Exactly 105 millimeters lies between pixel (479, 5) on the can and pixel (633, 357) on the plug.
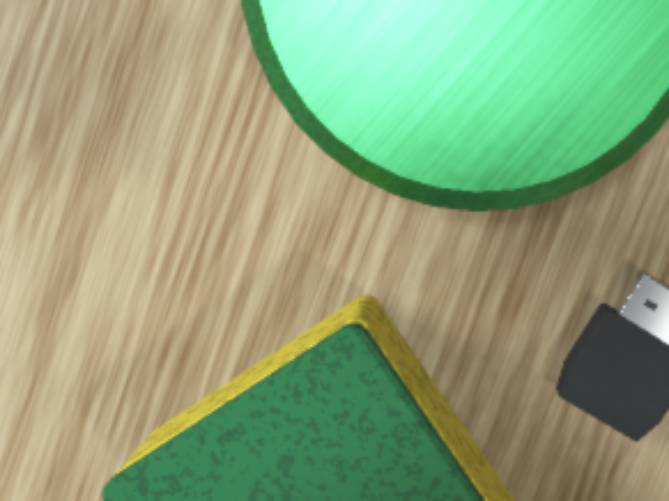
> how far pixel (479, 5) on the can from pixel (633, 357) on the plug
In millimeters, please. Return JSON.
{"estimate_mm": 105}
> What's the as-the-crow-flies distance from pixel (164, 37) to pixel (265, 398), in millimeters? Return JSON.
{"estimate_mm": 102}
